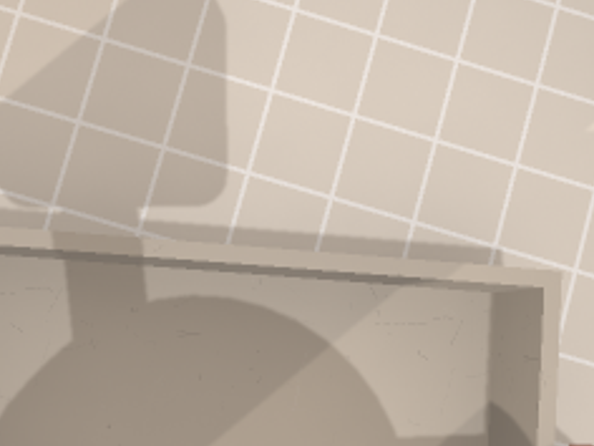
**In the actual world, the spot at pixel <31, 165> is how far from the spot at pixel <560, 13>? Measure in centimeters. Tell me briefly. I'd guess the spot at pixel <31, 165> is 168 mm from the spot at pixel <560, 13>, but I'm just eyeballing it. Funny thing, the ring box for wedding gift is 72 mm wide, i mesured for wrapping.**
About 12.5 cm, straight-line.

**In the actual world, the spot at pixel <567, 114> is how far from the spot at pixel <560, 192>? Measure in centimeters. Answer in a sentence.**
I'd say 1.8 cm.

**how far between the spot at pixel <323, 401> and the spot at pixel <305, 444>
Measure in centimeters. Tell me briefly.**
Straight line: 1 cm.

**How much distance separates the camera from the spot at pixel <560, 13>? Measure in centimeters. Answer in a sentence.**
It's 16.9 cm away.

